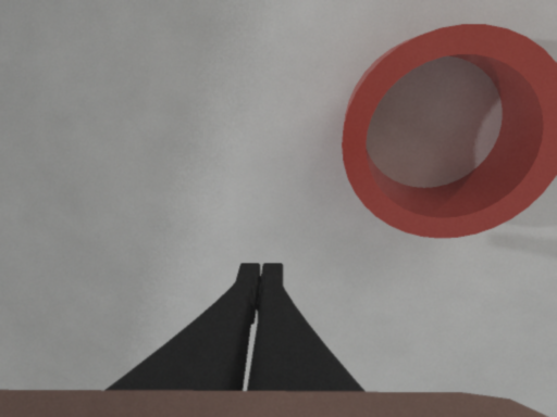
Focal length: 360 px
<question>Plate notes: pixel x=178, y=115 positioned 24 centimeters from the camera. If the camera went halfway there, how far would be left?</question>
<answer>12 centimeters</answer>
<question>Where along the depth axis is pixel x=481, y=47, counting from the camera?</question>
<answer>15.3 centimeters</answer>
